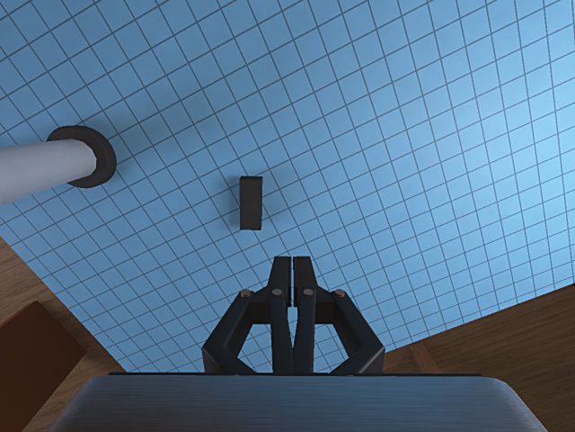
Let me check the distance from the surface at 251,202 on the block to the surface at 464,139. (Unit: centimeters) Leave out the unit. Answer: 34.3
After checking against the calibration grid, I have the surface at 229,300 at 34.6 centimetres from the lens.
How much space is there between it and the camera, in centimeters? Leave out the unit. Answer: 34.6
